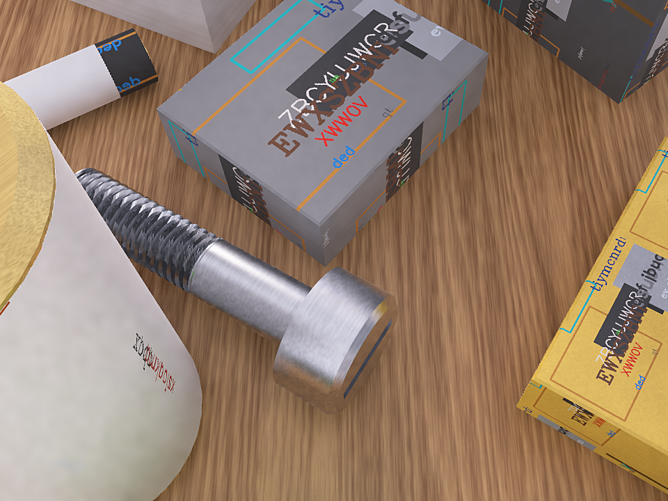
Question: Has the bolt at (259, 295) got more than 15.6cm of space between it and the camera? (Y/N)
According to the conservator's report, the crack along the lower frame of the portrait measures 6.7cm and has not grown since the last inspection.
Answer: Y

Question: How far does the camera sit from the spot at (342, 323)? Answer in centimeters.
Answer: approximately 19cm

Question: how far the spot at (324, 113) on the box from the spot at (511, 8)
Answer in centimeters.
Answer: approximately 9.8cm

